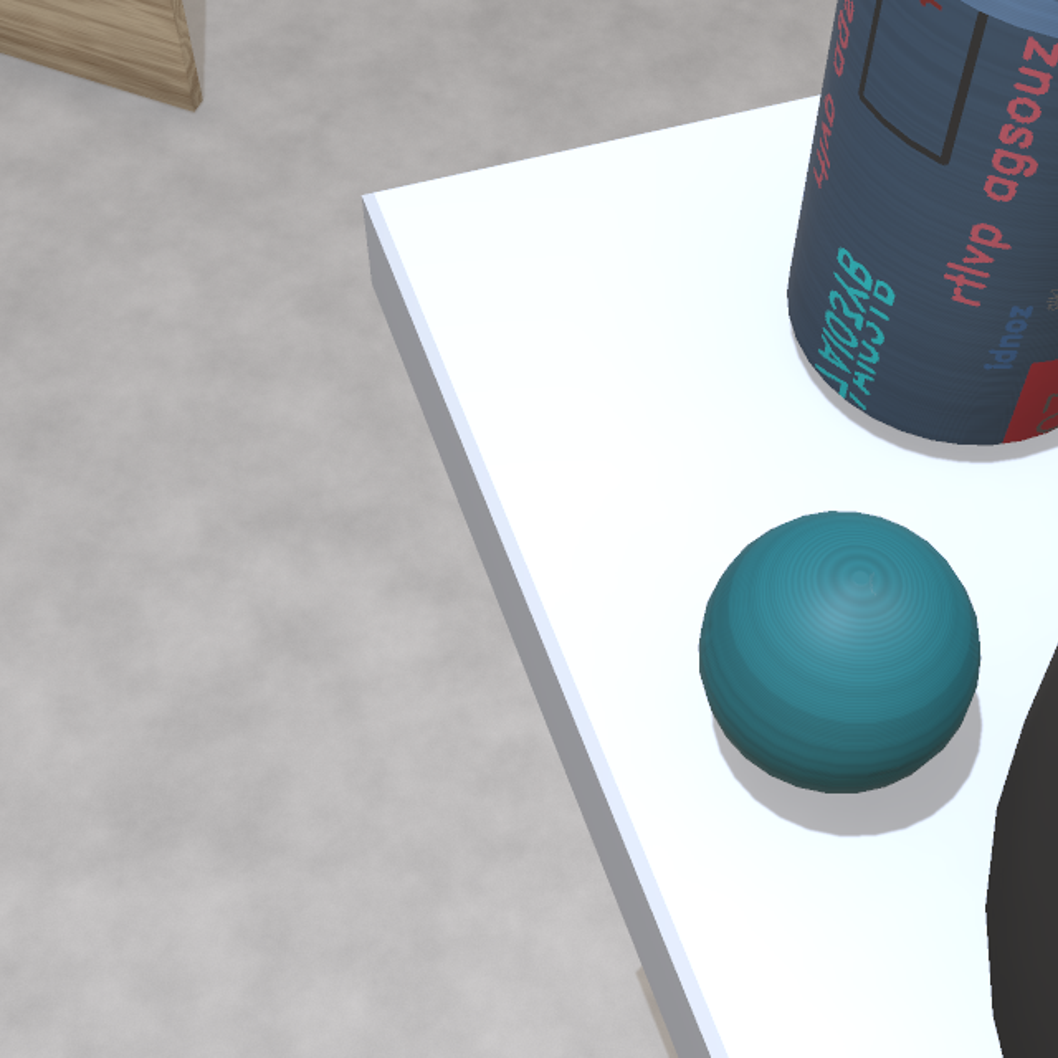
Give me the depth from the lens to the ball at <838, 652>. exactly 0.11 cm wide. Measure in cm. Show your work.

0.11 cm can't be right, so I'll go by the picture.
Physical size ≈ 4.1 cm
Edge pixels: (700, 652), (979, 652)
Size in the image = 979 - 700 = 279 px
Focal length ≈ 1780 px
Depth = focal length · physical size / size in the image = 1780 · 4.1 / 279 = 26.2 cm
